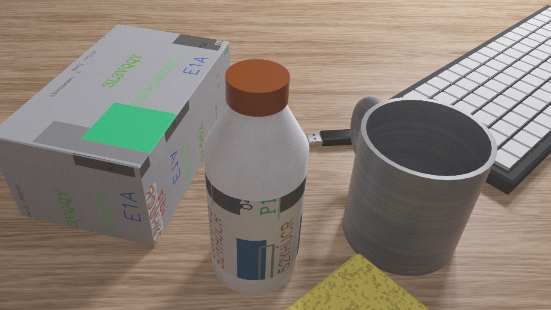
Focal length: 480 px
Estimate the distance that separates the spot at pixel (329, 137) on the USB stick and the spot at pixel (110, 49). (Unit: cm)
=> Approximately 18.6 centimetres
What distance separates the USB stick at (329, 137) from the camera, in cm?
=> Approximately 39.6 centimetres
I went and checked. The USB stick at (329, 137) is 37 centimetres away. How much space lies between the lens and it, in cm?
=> 37 centimetres
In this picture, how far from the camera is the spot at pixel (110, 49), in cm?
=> Approximately 34.5 centimetres
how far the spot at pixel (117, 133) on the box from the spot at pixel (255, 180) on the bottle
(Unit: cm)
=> Approximately 10.3 centimetres
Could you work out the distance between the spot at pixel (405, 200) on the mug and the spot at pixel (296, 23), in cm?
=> Approximately 34.3 centimetres
